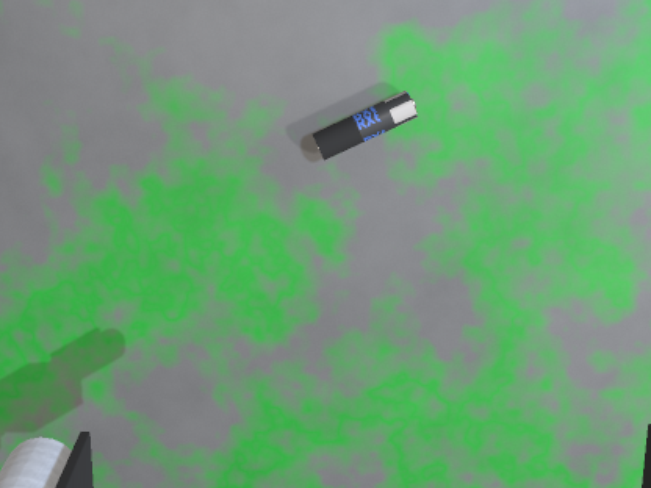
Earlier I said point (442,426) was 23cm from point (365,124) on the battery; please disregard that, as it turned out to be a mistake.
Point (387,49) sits 36cm from the camera.
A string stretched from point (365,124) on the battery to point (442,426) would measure 17cm.
